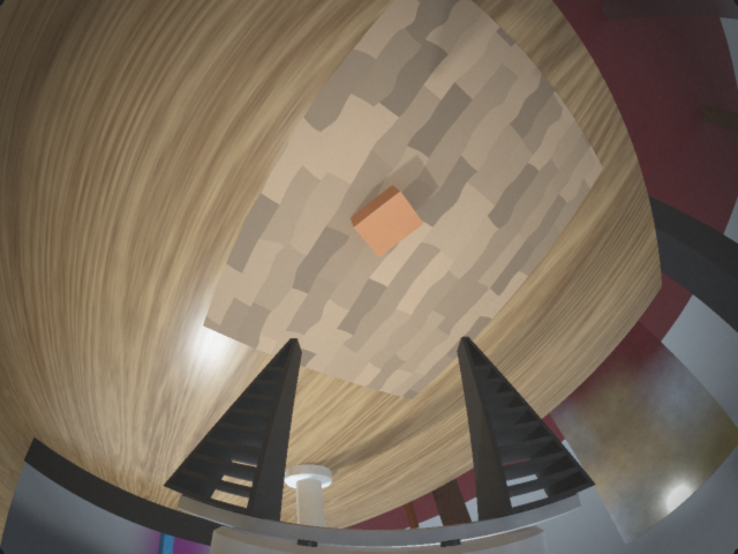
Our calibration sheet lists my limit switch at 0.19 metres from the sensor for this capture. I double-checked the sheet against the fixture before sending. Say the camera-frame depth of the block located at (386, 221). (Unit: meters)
Estimated at 0.204 metres.
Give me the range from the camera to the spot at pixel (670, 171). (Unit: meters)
Somewhere near 1.073 metres.
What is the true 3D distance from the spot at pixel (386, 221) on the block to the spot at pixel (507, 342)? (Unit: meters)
Roughly 0.252 metres.
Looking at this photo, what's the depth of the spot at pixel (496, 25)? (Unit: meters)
0.154 metres, roughly.
